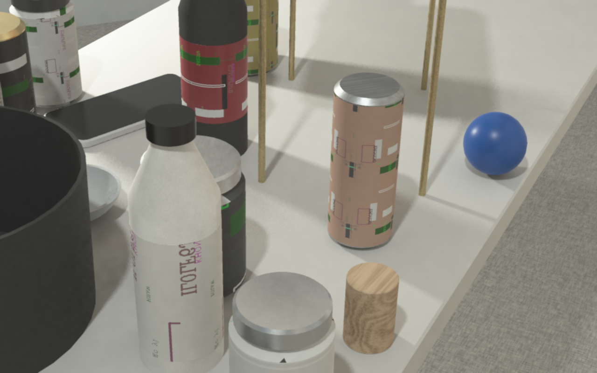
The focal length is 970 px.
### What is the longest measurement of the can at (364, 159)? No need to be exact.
14 centimetres.

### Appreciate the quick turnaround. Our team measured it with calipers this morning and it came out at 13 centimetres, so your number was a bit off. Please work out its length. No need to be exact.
13 centimetres.

